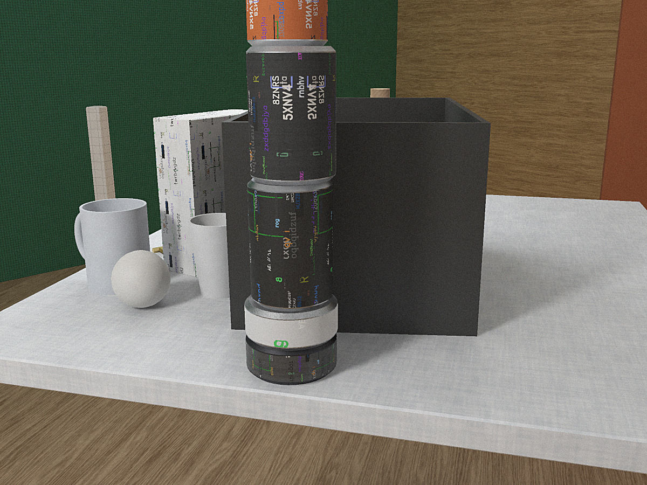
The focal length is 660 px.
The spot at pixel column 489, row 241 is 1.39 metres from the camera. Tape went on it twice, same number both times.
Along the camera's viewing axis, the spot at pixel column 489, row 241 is 1.39 metres out.
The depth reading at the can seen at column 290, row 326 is 0.76 metres.
